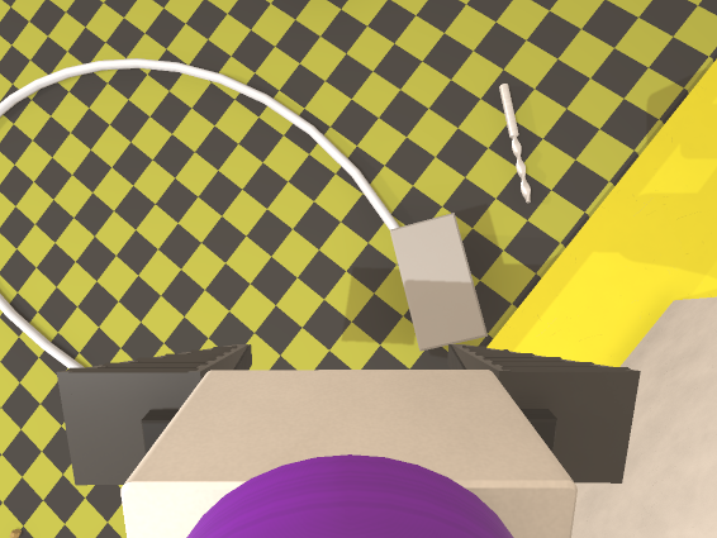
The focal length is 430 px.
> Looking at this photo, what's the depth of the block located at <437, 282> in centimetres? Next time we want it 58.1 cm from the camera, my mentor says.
18.9
